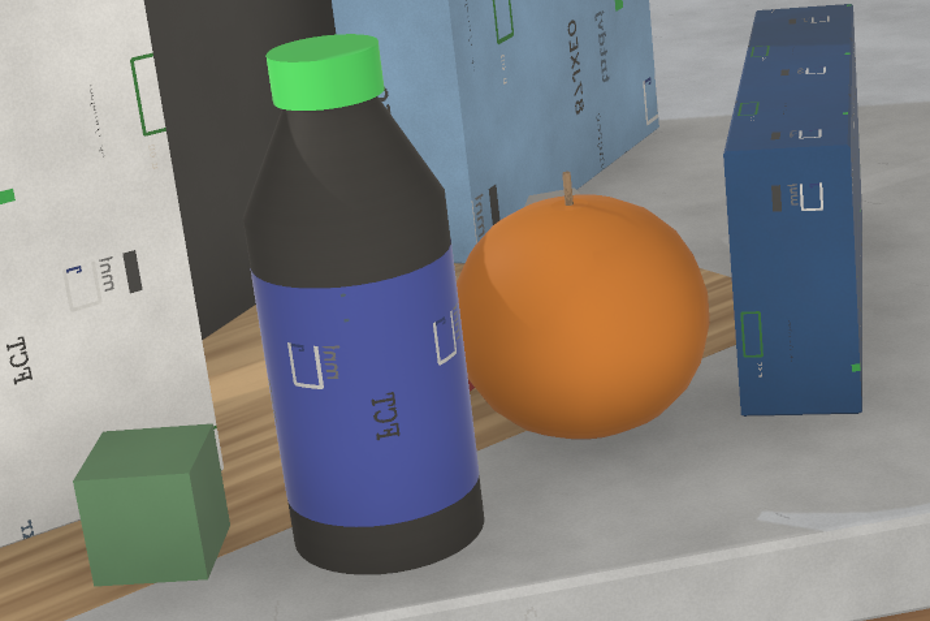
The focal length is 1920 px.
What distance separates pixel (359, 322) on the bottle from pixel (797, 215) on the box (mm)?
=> About 149 mm.
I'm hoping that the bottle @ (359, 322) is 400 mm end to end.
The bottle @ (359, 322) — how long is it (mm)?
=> About 147 mm.
